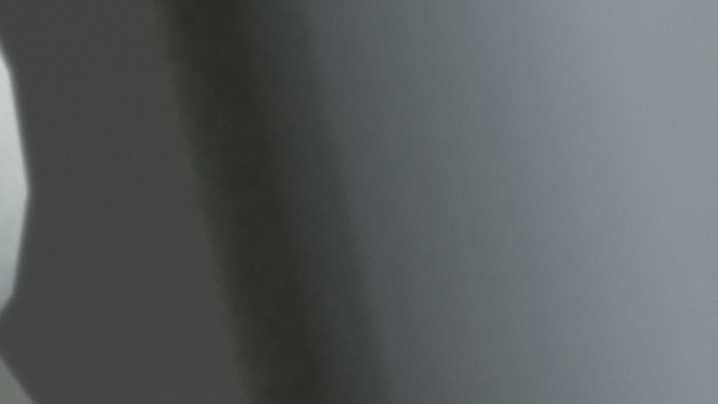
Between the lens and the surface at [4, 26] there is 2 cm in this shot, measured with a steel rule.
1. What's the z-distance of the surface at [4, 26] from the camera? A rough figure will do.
2 cm can't be right. It looks like about 1.97 m.
